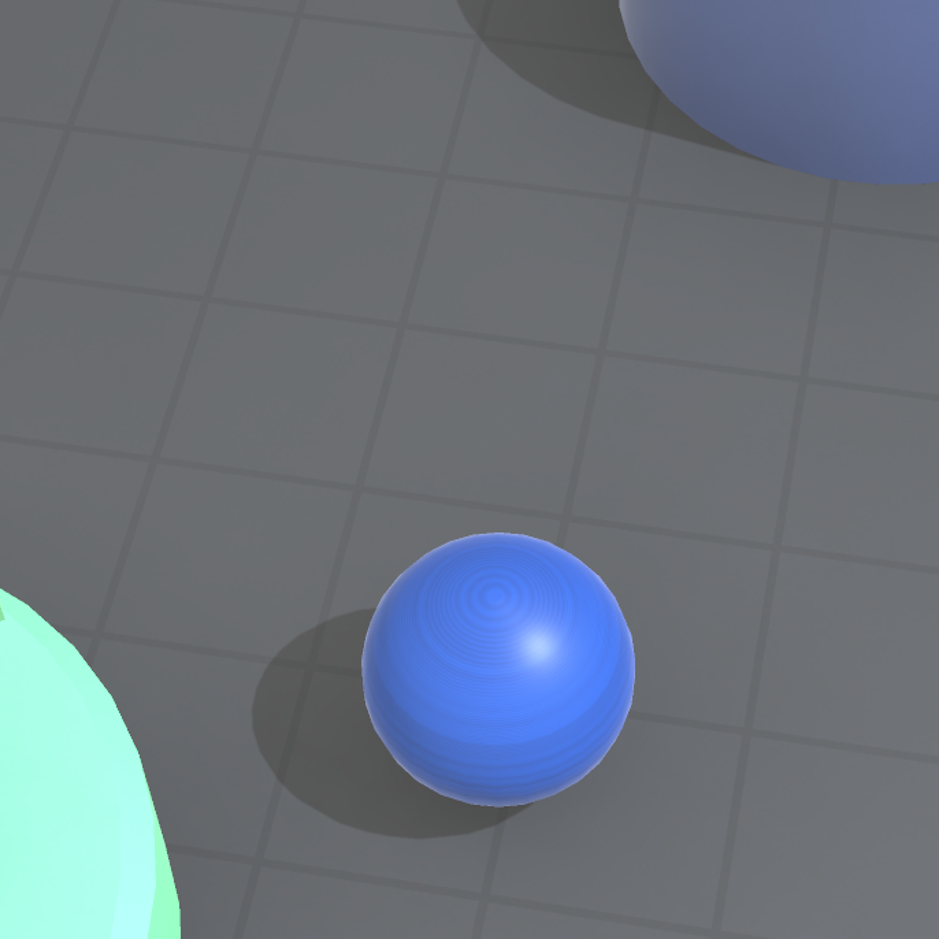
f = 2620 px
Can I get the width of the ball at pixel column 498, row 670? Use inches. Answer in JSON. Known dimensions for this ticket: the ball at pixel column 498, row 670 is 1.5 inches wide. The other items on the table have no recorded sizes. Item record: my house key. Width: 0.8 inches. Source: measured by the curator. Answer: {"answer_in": 1.5}
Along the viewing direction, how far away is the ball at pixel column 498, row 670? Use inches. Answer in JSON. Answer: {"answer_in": 14}
